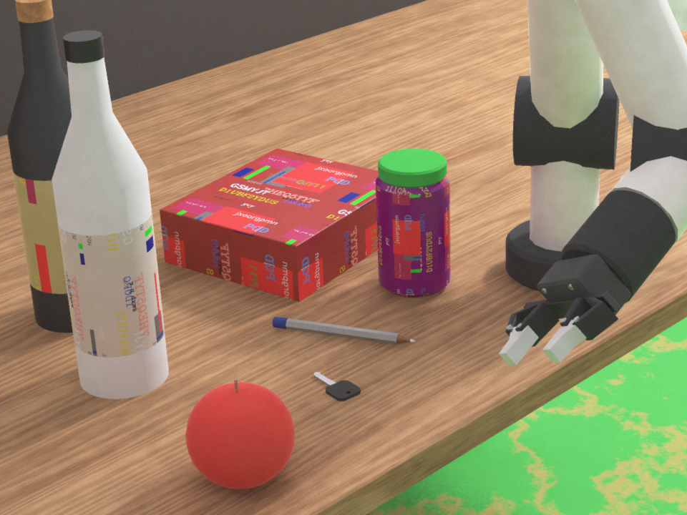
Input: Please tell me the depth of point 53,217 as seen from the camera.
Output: around 1.225 meters
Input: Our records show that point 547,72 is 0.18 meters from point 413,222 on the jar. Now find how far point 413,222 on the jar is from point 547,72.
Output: 0.18 meters
